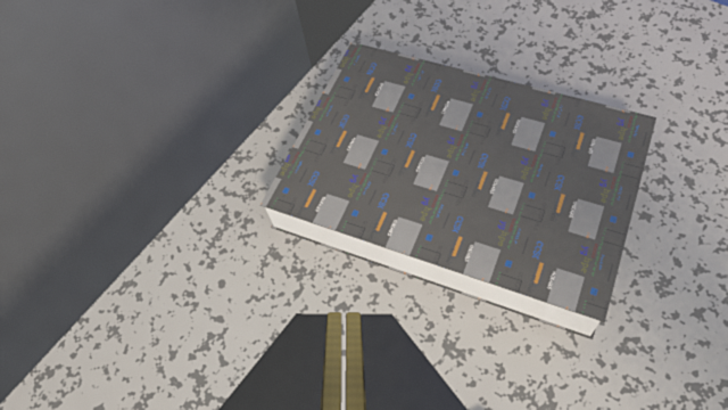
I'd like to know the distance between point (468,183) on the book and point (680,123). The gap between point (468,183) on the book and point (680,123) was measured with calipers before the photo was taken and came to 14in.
14in
